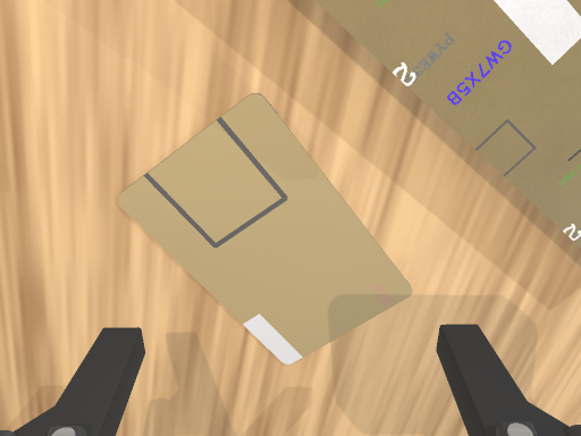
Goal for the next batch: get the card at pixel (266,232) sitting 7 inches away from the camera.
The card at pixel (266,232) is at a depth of 6 inches.
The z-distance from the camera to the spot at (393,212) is 6 inches.
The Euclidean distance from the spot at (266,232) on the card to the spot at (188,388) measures 3 inches.
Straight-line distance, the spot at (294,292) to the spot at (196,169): 2 inches.
